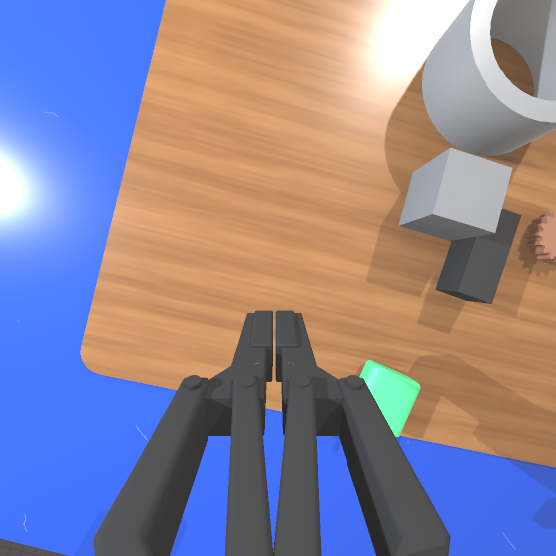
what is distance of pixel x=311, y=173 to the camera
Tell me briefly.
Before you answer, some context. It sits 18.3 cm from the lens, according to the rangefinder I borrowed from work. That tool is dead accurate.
That's 18.3 cm.
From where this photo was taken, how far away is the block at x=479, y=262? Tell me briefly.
It's 16.9 cm away.
